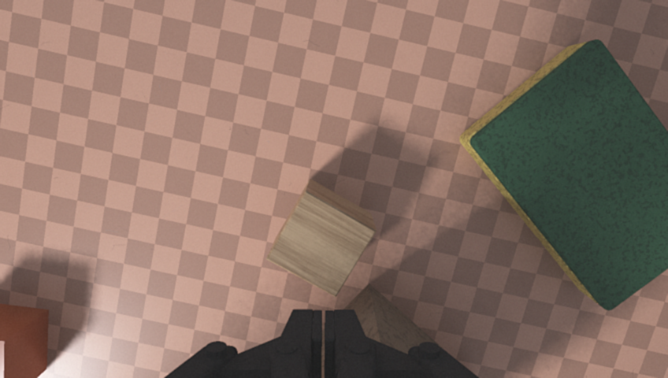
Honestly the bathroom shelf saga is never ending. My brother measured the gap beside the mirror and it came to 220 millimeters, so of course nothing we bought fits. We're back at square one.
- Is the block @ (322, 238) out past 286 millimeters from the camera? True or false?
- False.
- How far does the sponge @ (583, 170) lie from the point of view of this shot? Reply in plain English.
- The z-distance from the camera to the sponge @ (583, 170) is 202 millimeters.
